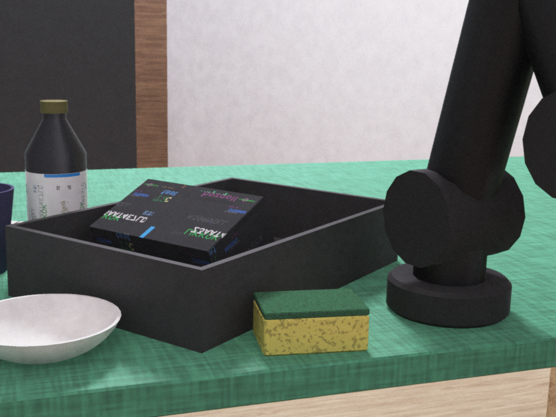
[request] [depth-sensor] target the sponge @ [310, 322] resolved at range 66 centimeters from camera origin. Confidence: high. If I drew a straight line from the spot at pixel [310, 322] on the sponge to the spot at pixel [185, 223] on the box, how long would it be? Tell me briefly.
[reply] I get 18.7 centimeters.
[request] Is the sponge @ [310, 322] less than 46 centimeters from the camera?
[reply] No.
